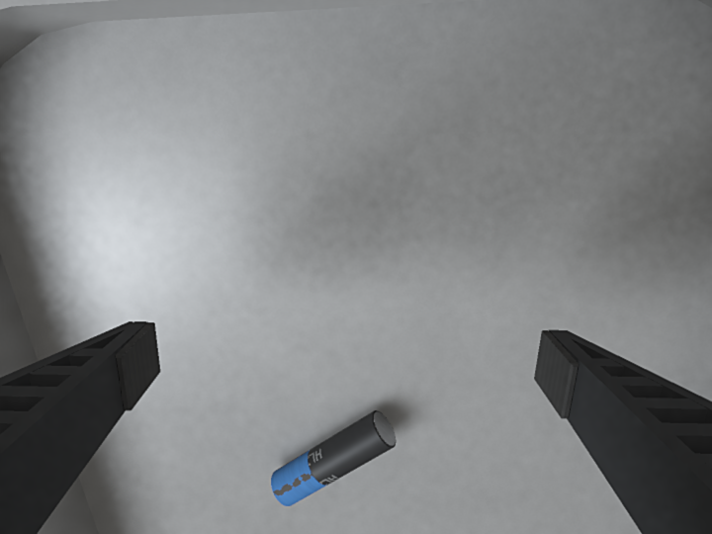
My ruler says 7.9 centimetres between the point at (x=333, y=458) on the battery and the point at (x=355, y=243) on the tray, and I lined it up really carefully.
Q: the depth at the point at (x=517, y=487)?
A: about 18.5 centimetres
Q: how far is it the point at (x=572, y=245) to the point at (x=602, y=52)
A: about 5.5 centimetres
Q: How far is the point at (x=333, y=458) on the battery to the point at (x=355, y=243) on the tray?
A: 7.9 centimetres
